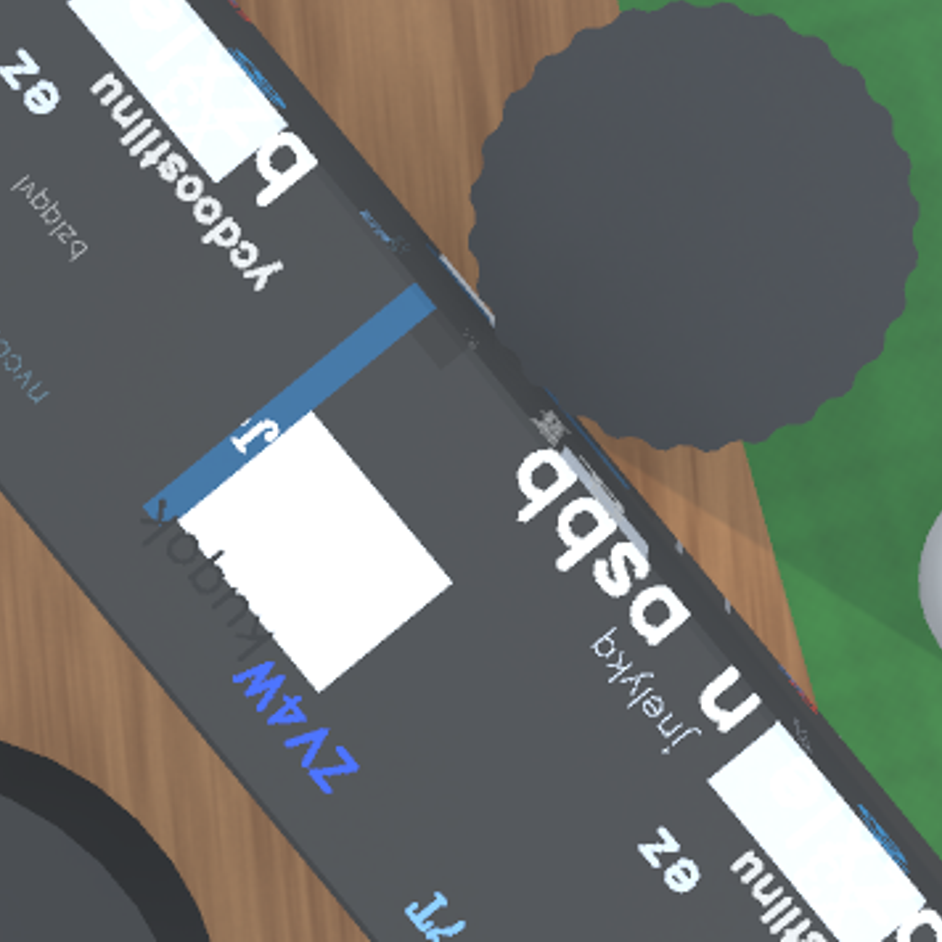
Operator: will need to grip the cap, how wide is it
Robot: 4 cm
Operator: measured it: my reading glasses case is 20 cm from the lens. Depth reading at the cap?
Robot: 30 cm
